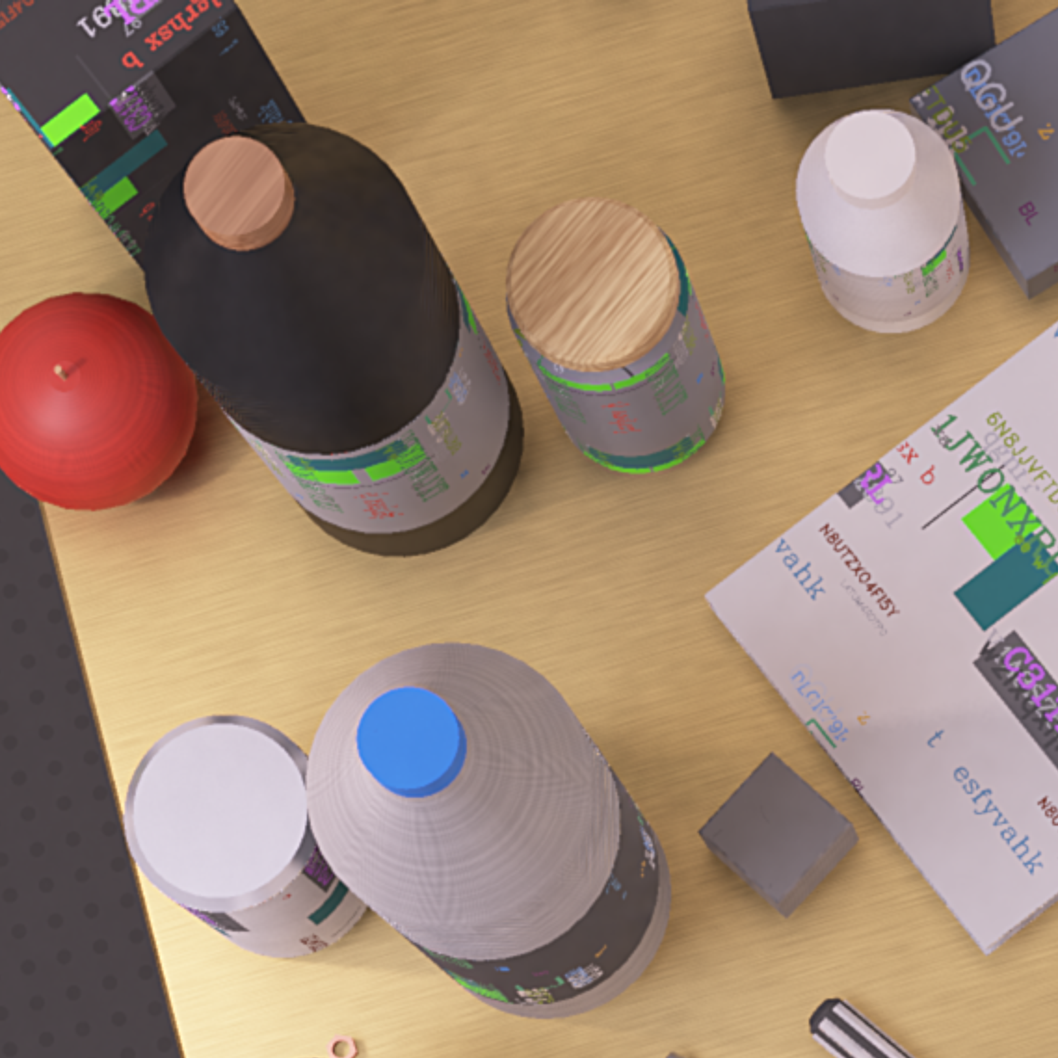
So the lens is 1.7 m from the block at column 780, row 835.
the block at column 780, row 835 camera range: 1.7 m
